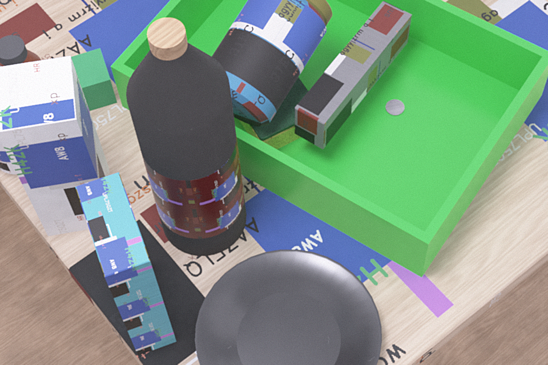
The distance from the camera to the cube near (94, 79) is 112.9 cm.
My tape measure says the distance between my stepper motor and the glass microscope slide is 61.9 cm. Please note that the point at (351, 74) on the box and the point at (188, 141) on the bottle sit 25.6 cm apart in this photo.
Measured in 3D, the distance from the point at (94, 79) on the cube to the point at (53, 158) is 18.8 cm.
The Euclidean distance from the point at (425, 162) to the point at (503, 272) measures 14.4 cm.
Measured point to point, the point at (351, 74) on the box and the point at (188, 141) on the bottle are 25.6 cm apart.
